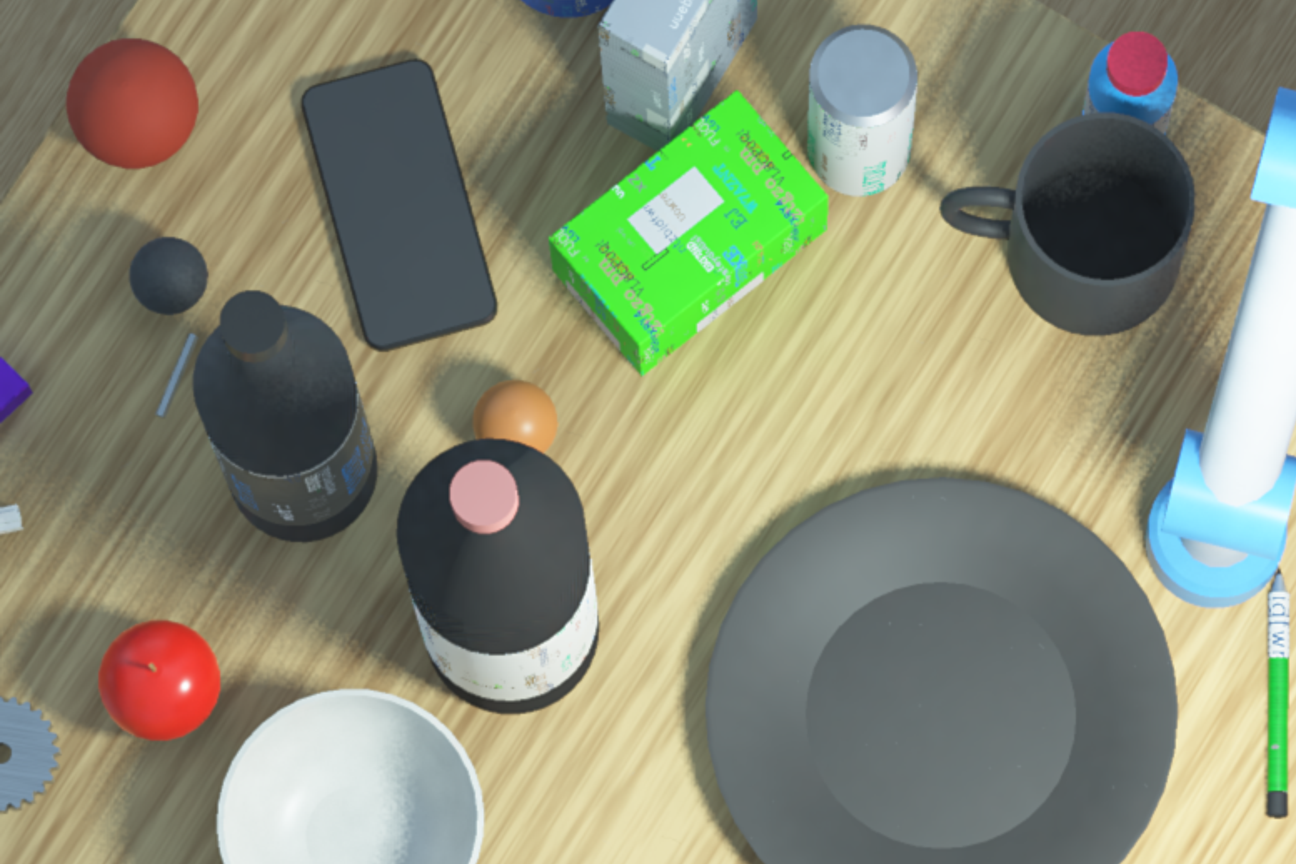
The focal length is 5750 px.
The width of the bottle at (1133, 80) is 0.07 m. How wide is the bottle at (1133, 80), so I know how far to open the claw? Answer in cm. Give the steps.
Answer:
Real size = 7.0 cm (from the question)
No estimate is needed, so the answer is 7.0 cm.
